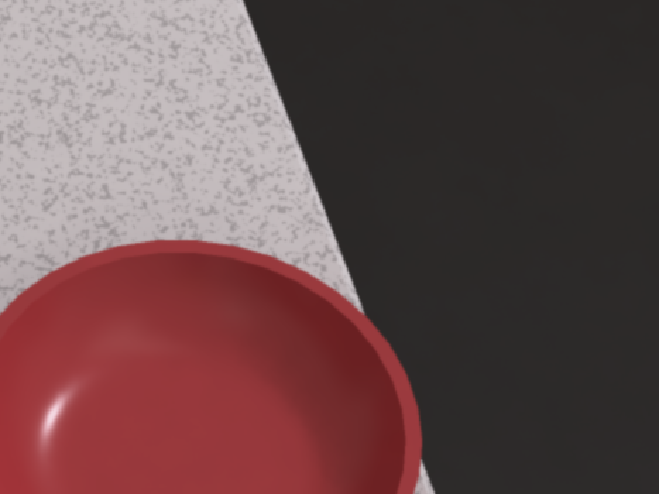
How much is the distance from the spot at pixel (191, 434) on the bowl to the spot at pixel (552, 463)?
818 millimetres
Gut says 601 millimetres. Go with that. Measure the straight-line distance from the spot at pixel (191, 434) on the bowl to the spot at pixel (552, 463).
818 millimetres
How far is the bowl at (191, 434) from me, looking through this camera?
661 millimetres
